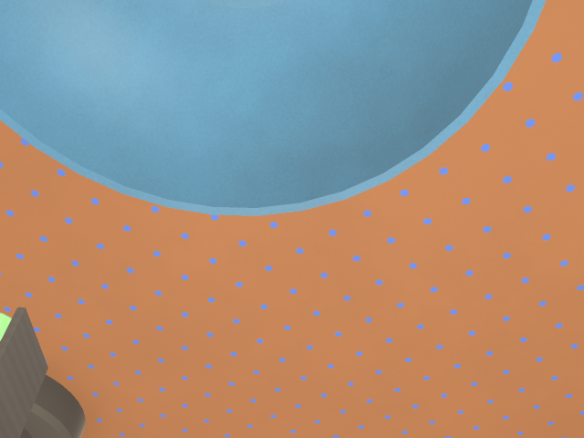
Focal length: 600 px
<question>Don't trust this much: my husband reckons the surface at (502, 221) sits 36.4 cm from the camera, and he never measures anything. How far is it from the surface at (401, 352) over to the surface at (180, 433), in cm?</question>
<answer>14.3cm</answer>
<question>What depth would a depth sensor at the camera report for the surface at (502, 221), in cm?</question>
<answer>23.6cm</answer>
